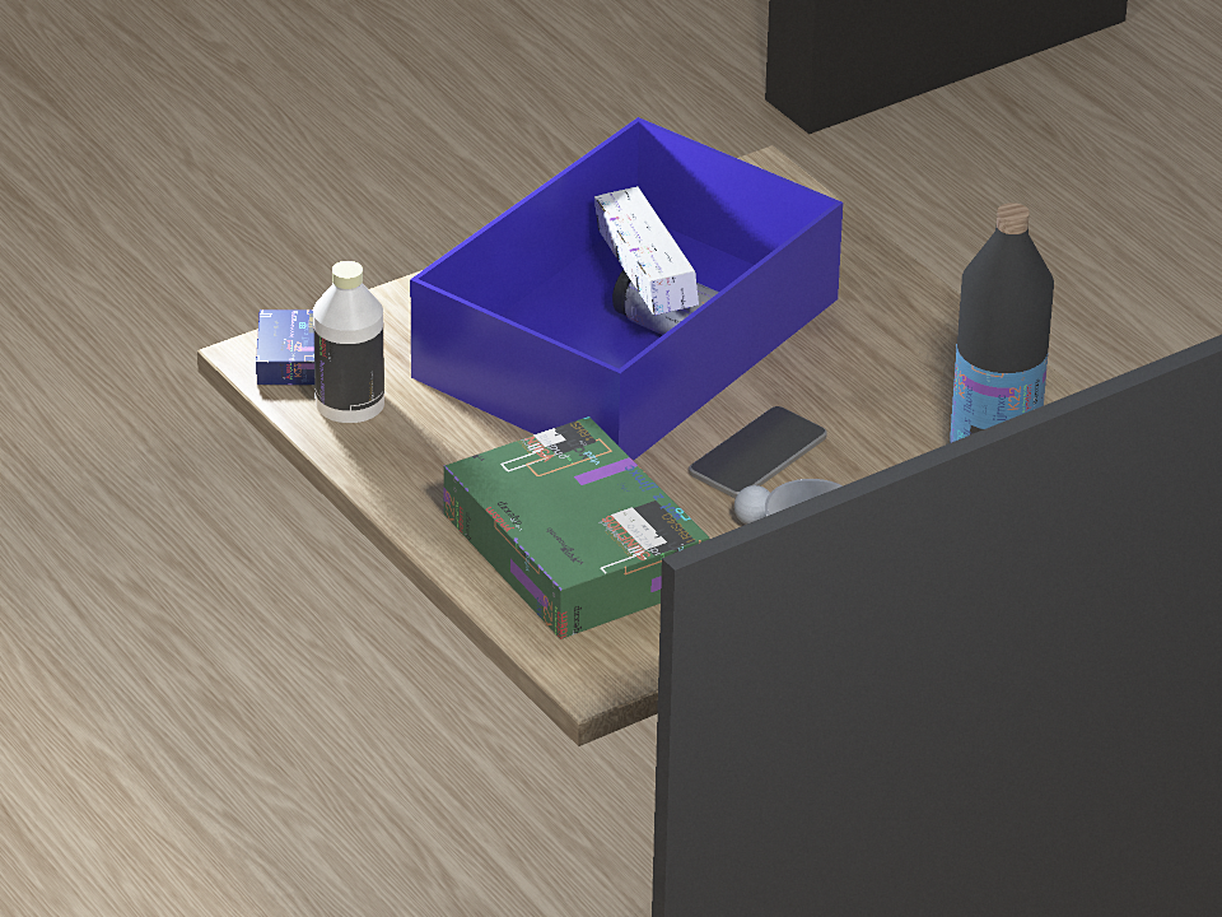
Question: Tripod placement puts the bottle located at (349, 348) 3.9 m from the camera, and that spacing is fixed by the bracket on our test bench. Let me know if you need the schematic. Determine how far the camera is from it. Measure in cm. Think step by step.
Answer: Distance from the camera = 390.0 cm (from the question)
No estimate is needed, so the answer is 390.0 cm.
